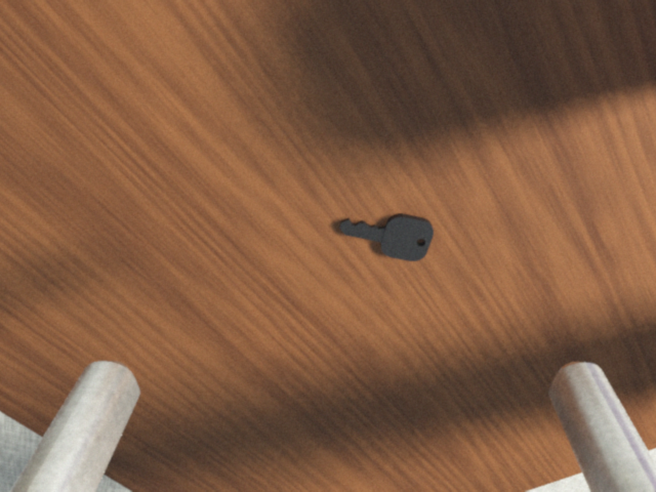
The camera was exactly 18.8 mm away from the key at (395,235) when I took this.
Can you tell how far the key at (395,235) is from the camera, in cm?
It looks closer to 18.8 cm, so I'd double-check that 18.8 mm.
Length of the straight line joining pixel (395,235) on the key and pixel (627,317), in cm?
12.4 cm
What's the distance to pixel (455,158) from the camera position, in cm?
17.2 cm
